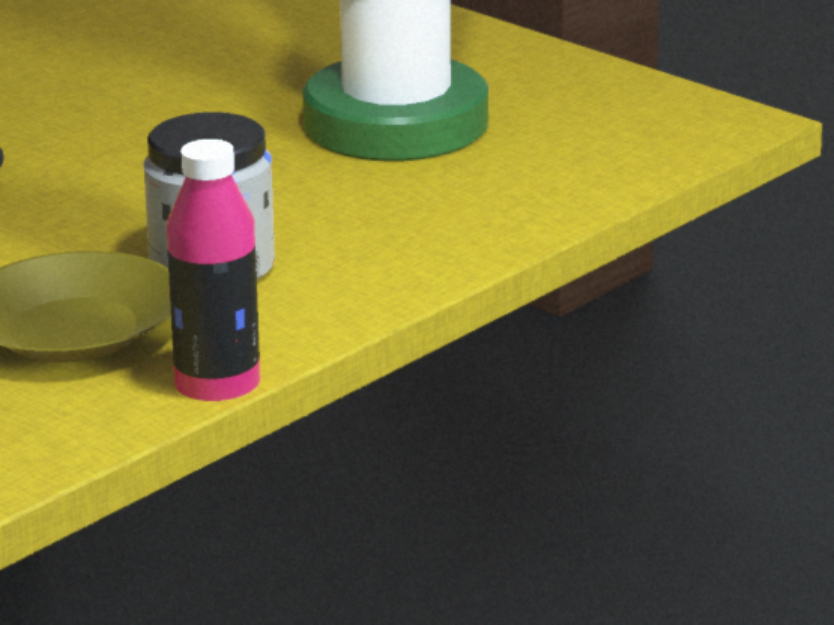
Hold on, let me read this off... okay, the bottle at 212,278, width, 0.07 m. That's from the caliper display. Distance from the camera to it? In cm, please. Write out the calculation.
True size ≈ 7.0 cm (as stated)
Edges: (168, 272), (255, 268)
Size in the image = √((255 - 168)² + (272 - 268)²) = 87 px
Focal length ≈ 2520 px
Depth = focal length · true size / size in the image = 2520 · 7.0 / 87 = 202.8 cm
